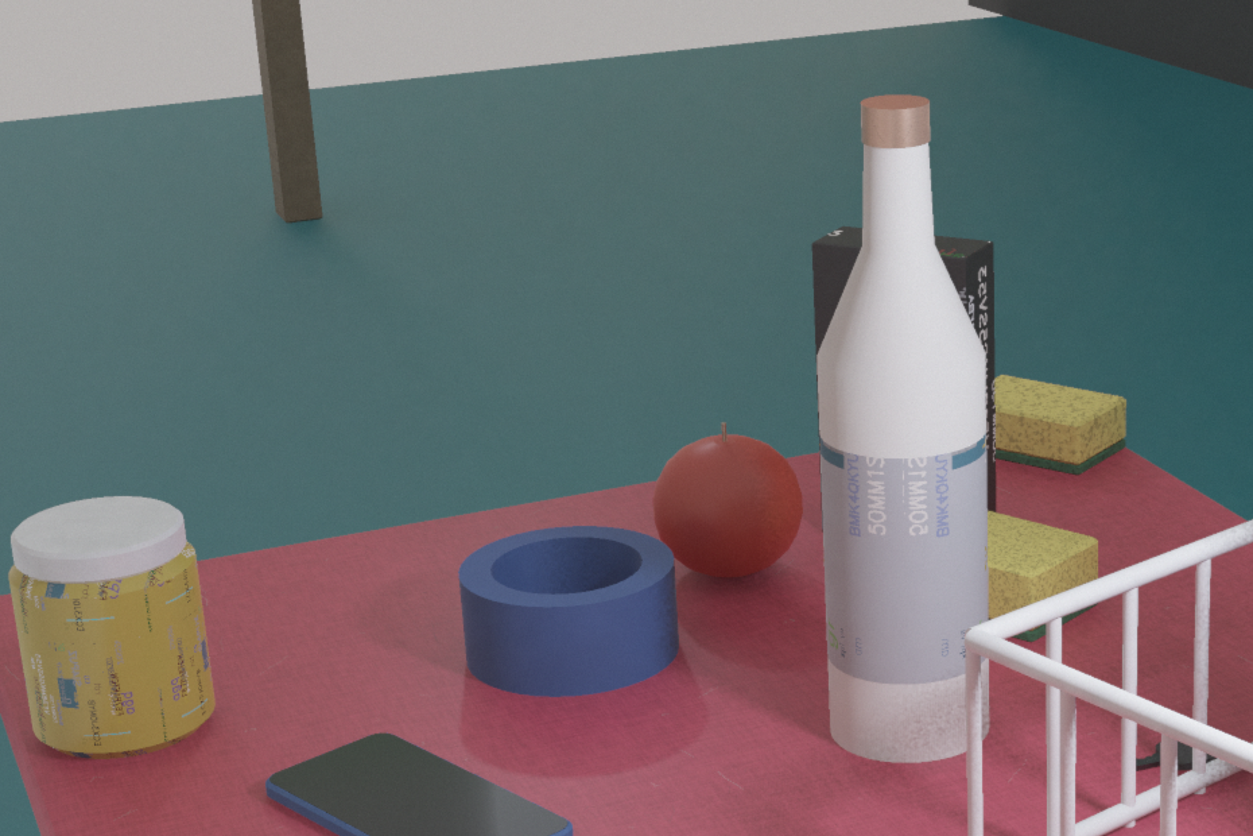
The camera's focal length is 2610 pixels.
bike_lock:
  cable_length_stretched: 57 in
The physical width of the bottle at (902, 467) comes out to 2.9 in.
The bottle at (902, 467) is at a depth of 45.6 in.
